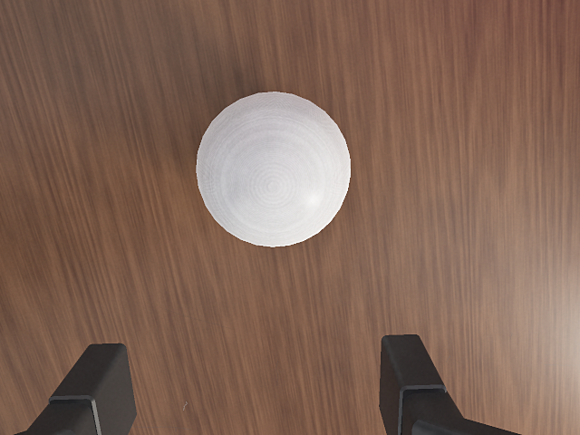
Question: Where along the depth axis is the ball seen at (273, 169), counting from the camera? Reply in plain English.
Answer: It's 13.9 centimetres away.

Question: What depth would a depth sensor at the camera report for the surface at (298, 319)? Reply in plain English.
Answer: I'd estimate 21.7 centimetres.

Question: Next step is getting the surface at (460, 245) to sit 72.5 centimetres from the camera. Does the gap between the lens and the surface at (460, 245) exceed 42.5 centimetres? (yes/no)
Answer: No.

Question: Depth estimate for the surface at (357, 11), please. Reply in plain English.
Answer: Roughly 17.9 centimetres.

